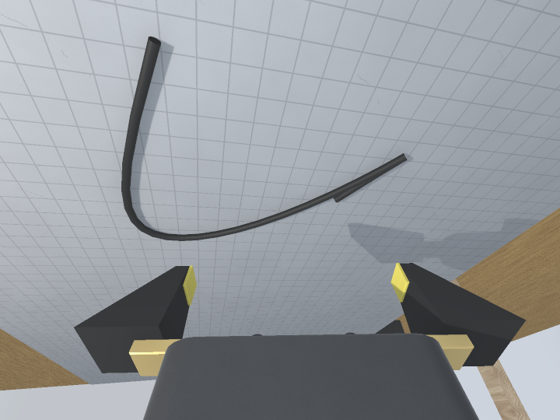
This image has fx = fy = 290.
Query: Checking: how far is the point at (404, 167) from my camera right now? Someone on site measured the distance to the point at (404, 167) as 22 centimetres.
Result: 22 centimetres
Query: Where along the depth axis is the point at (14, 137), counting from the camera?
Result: 16.7 centimetres
